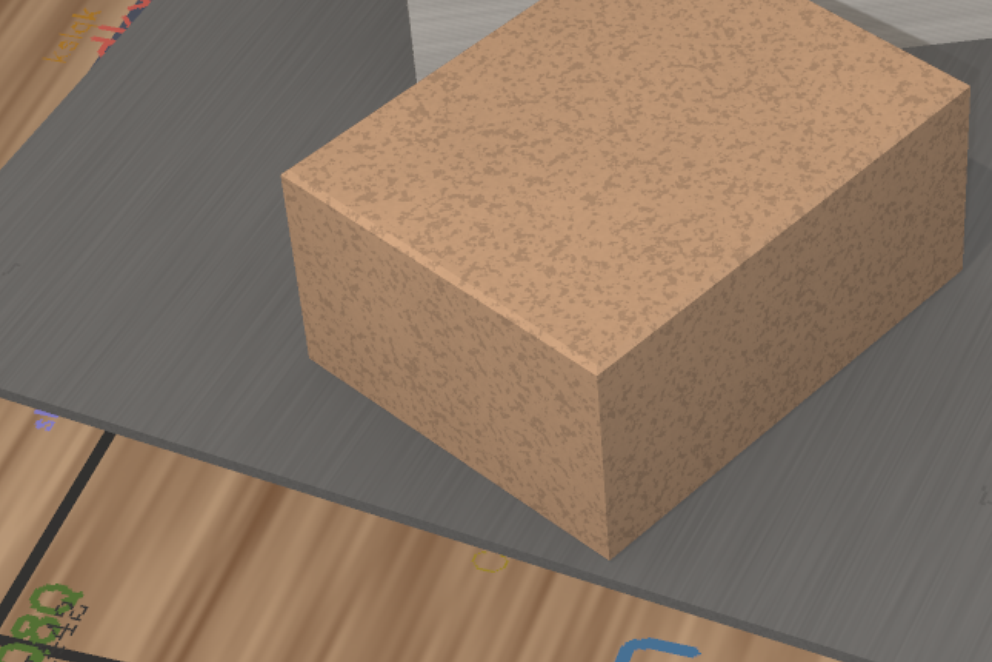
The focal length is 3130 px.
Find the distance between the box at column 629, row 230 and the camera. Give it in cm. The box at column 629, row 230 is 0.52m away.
52

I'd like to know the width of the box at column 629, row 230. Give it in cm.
10.7

